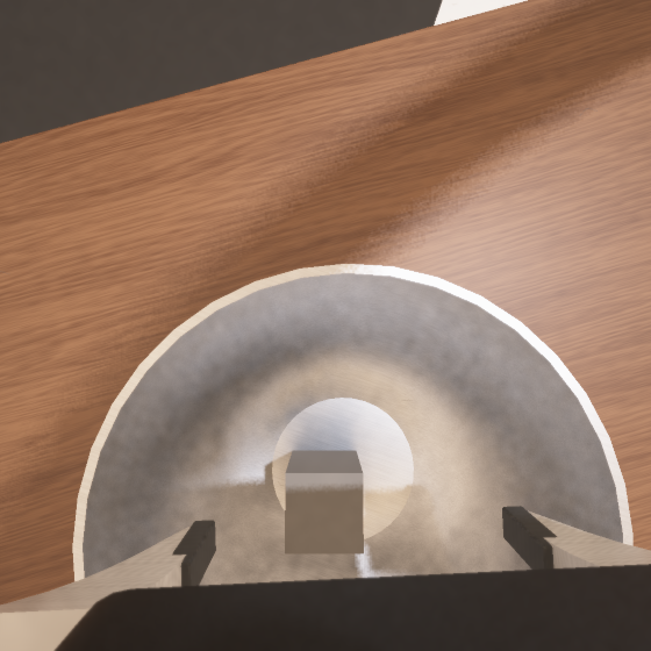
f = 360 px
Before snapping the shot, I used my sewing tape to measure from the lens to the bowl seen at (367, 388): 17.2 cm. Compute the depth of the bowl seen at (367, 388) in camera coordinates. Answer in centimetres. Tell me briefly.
17.2 cm.

